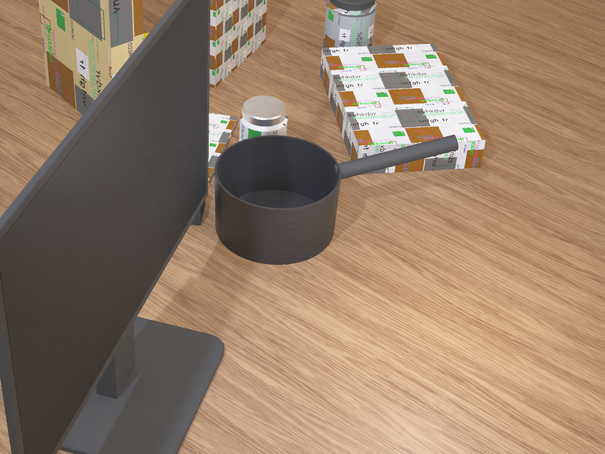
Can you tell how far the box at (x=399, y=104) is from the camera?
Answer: About 1.76 meters.
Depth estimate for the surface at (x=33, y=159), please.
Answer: About 1.68 meters.
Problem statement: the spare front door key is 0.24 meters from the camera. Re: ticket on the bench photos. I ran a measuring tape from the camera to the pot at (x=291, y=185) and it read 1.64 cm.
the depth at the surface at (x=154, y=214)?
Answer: About 1.26 meters.
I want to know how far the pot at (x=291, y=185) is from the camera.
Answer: I think there's been a mix-up: it looks like 1.64 meters, not 1.64 cm.
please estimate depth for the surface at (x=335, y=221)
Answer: About 1.61 meters.
